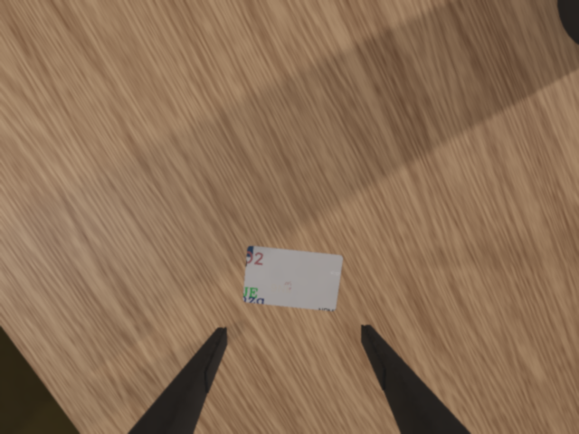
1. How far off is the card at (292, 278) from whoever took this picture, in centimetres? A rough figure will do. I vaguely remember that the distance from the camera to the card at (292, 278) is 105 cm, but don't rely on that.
23
